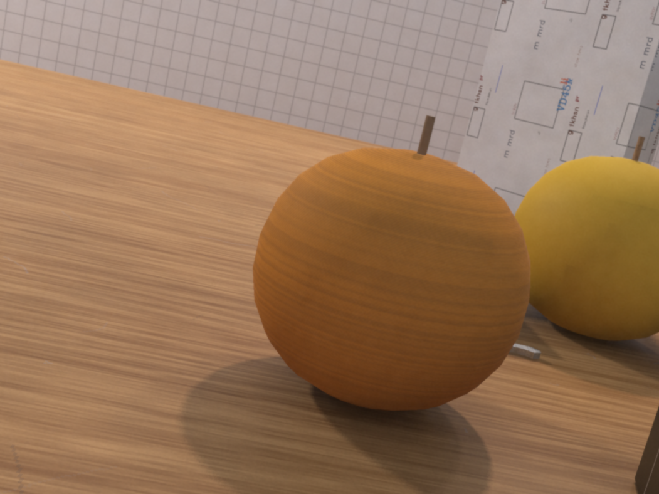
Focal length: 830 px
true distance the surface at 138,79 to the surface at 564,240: 30.7 inches
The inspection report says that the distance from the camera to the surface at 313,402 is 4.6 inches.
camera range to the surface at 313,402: 4.6 inches
